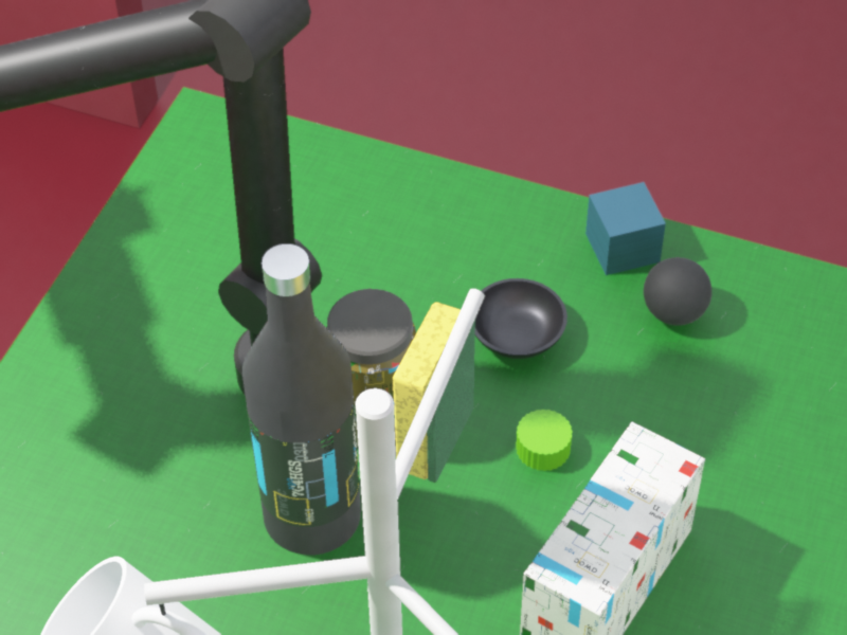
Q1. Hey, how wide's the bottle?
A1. 7.4 centimeters

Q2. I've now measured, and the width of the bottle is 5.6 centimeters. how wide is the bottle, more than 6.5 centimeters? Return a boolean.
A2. false

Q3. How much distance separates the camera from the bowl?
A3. 116.1 centimeters

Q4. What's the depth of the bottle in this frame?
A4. 94.9 centimeters

